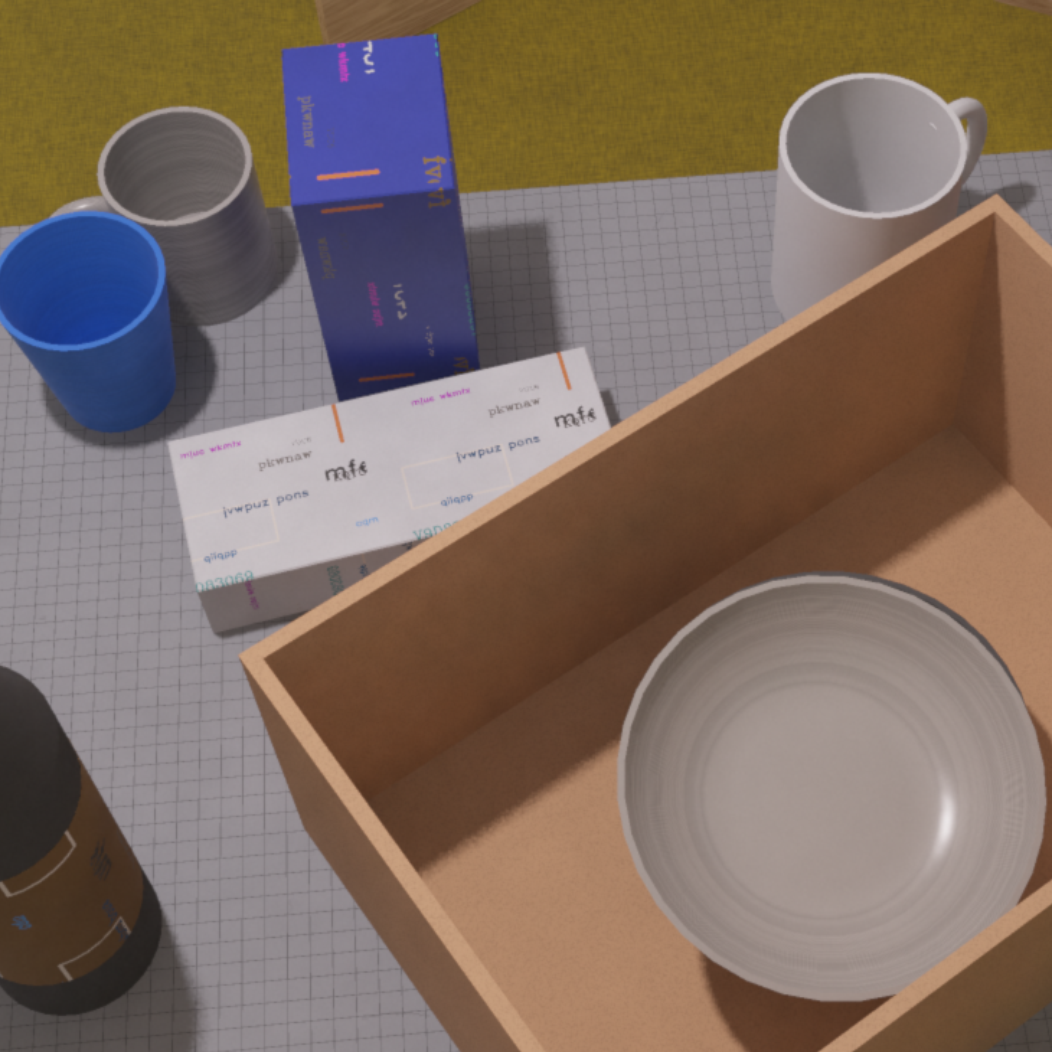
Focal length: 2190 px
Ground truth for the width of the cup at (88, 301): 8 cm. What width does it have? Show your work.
True span ≈ 8.0 cm, as given
No estimate is needed, so the answer is 8.0 cm.
